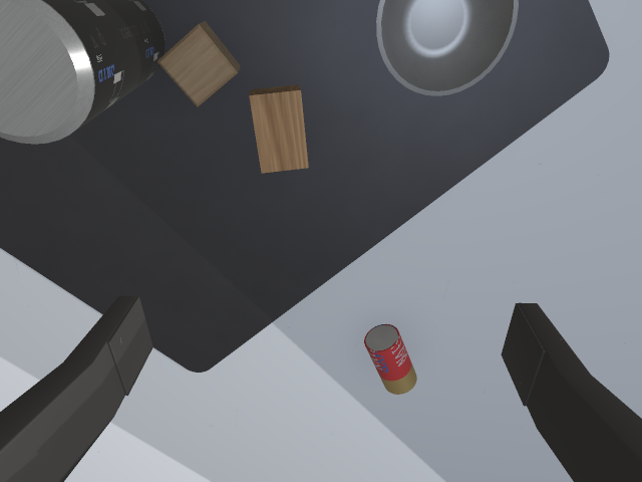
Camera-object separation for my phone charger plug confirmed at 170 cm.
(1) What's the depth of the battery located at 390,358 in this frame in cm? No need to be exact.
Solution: 38 cm
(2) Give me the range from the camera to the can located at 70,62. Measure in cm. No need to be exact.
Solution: 15 cm
